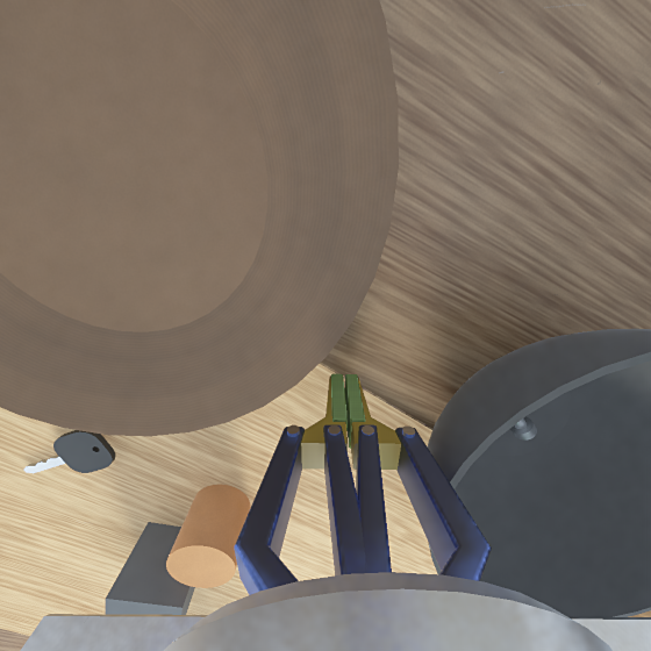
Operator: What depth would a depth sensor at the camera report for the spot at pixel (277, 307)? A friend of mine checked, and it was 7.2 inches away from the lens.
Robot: That's 7.2 inches.
